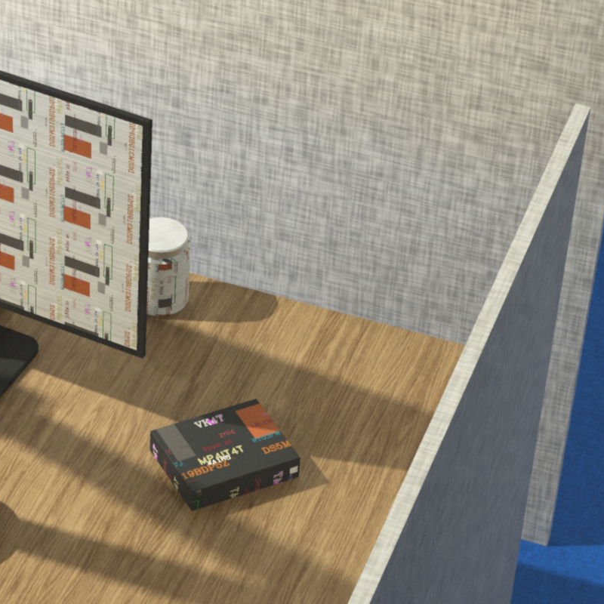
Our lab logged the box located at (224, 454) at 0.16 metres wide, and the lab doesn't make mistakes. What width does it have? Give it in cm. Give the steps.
True size ≈ 16.0 cm (as stated)
Answer: 16.0 cm
